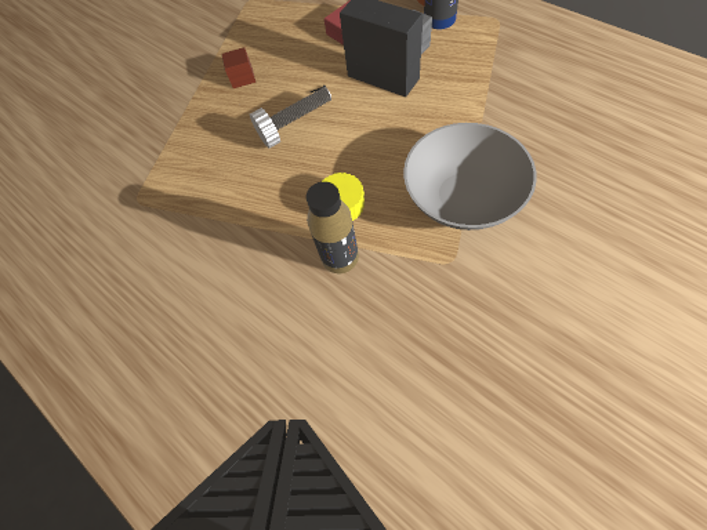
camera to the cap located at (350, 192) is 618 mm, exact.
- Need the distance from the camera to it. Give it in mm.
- The camera is 618 mm from the cap located at (350, 192).
